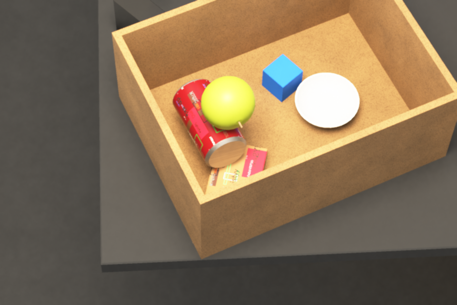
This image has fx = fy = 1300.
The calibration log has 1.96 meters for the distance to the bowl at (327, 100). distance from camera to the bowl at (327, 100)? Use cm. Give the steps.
Depth = 196.0 cm (your figure)
There's nothing to calculate: the depth is 196.0 cm.
